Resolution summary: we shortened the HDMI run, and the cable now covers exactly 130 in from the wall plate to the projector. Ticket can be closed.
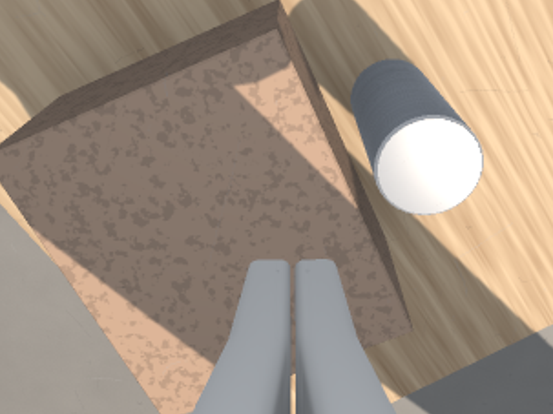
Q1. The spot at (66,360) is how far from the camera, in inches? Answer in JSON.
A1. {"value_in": 11.6}

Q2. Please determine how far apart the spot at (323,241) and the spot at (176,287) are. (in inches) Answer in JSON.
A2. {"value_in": 2}

